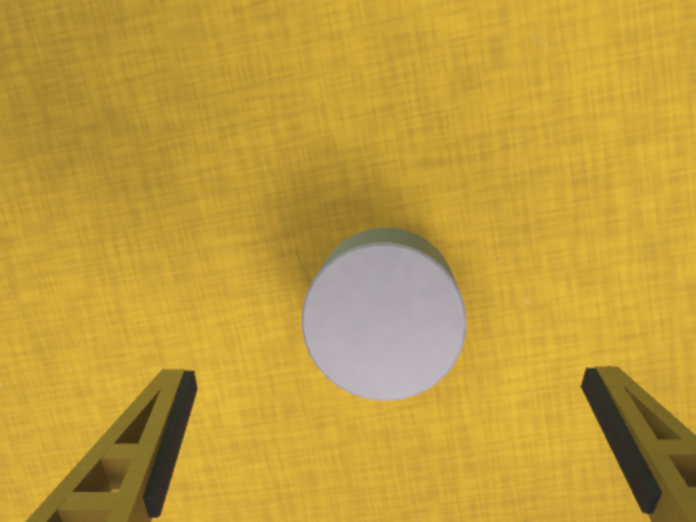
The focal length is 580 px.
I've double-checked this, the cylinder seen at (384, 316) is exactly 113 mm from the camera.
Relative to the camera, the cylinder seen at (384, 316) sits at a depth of 113 mm.
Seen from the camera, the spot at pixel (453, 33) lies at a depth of 122 mm.
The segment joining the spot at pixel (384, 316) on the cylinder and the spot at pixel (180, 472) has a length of 74 mm.
